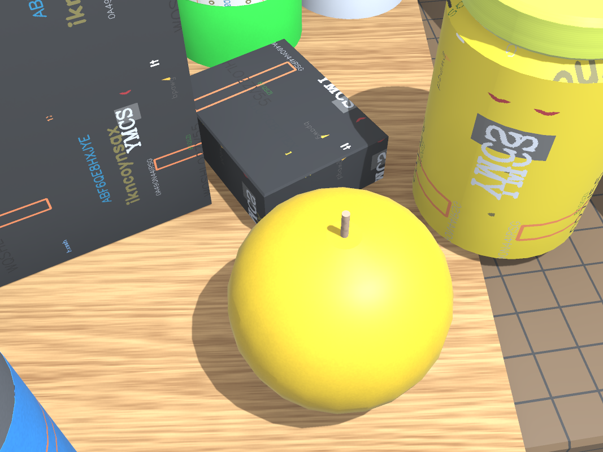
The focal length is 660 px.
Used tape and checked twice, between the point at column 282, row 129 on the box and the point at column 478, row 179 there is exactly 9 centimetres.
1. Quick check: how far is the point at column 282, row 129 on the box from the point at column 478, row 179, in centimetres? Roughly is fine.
9 centimetres
